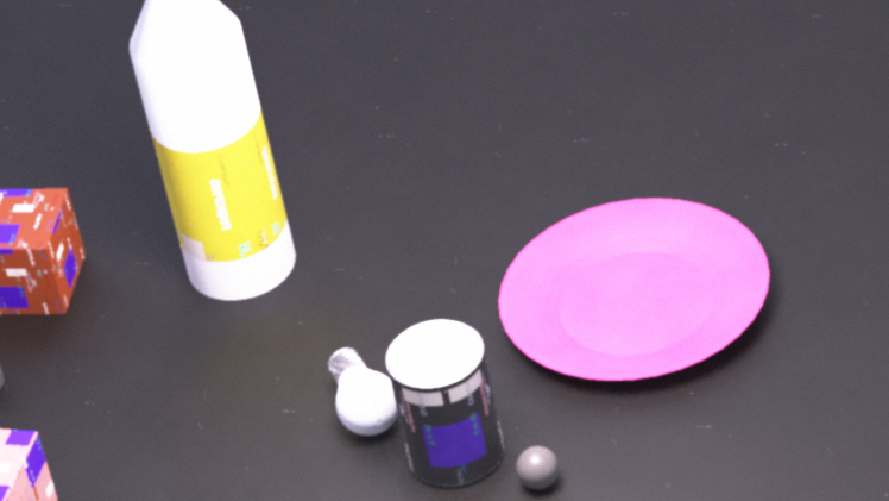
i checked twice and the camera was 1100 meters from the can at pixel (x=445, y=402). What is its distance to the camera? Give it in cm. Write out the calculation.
1100 meters can't be right, so I'll go by the picture.
Physical span ≈ 12.5 cm
Edges: (427, 323), (463, 483)
Span in pixels = √((463 - 427)² + (483 - 323)²) = 164 px
Focal length ≈ 4690 px
Distance from the camera = focal length × physical span / span in pixels = 4690 × 12.5 / 164 = 357.5 cm
